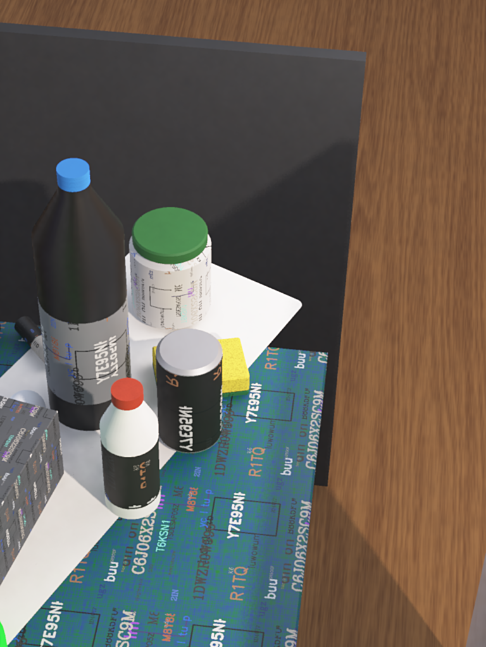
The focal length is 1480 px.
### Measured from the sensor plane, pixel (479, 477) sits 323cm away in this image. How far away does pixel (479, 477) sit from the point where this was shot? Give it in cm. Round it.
323cm from the camera.

